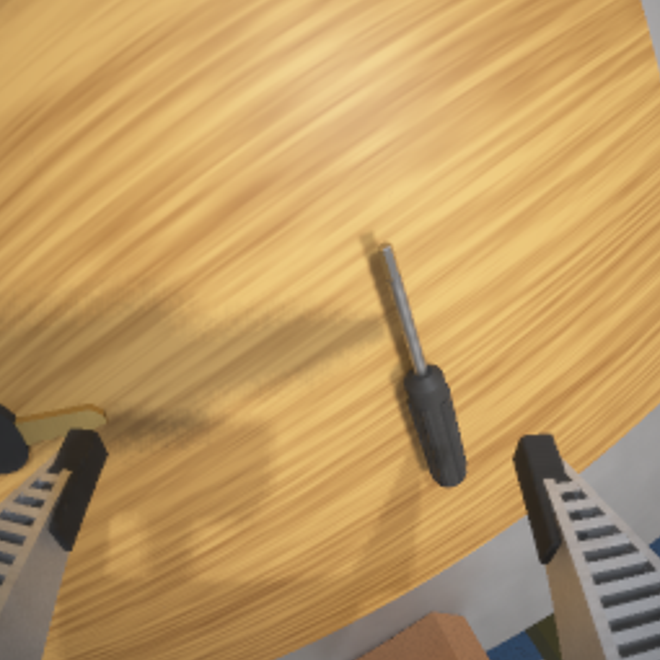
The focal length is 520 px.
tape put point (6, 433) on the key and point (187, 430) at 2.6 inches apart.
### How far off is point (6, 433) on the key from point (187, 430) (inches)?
2.6 inches

